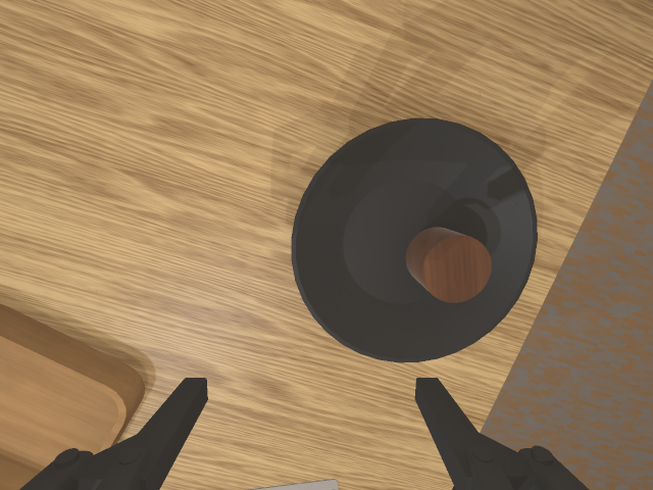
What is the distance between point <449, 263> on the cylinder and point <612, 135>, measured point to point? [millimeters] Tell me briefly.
Straight line: 153 mm.
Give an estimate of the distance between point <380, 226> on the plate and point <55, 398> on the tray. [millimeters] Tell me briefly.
~269 mm
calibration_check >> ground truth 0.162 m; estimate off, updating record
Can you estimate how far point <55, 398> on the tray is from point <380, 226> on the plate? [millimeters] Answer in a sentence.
I get 162 mm.
